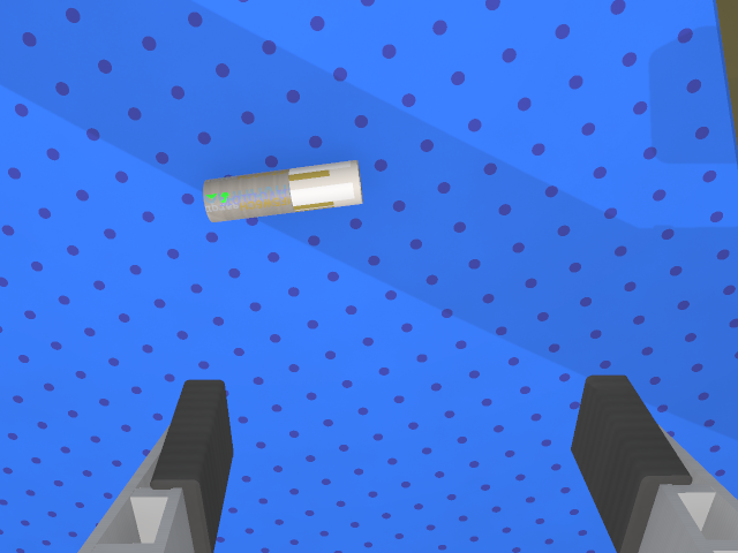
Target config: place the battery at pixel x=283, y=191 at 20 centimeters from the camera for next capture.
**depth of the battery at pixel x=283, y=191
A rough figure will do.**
26 centimeters

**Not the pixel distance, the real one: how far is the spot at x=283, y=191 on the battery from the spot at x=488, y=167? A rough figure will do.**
9 centimeters

